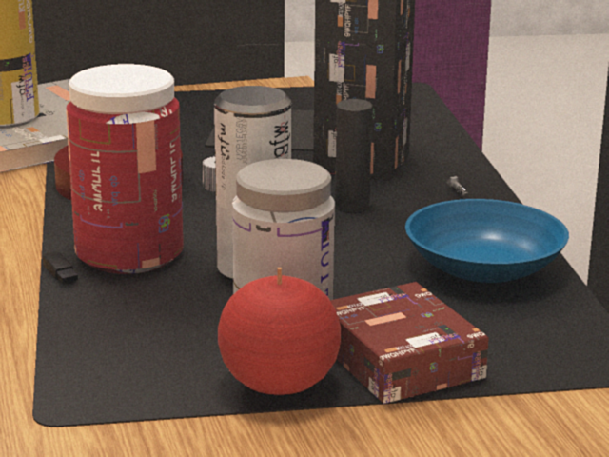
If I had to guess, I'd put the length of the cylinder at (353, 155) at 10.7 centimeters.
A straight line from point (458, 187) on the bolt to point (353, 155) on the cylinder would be 10.7 centimeters long.
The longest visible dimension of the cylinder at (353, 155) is 9.1 centimeters.
